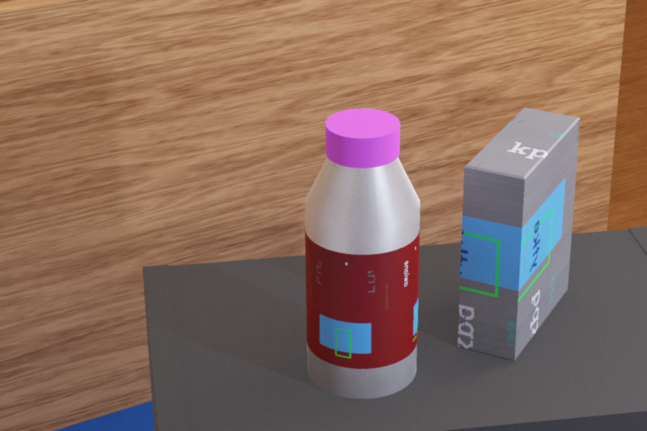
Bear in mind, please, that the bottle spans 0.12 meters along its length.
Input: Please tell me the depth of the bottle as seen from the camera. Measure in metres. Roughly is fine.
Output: About 0.61 meters.
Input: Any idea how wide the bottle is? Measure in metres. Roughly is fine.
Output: About 0.05 meters.
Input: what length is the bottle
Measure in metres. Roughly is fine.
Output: 0.12 meters.
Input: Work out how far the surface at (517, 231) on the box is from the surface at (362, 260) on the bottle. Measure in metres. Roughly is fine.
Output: About 0.07 meters.
